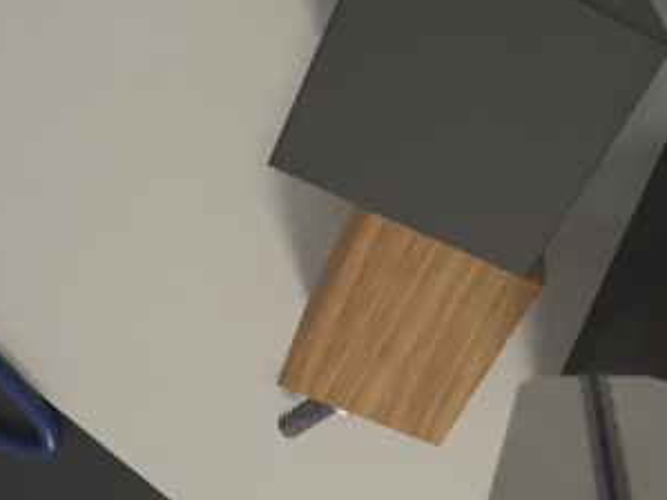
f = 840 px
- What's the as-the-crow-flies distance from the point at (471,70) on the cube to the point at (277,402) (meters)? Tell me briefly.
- Estimated: 0.151 m.
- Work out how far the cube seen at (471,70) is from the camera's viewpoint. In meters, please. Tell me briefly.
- Looks like 0.141 m.
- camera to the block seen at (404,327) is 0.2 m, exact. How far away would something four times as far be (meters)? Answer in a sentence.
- Going by the figure you gave, it's 0.8 m.
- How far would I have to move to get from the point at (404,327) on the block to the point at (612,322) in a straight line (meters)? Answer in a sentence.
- I get 0.054 m.
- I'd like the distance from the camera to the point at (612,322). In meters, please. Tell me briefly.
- 0.206 m from the camera.
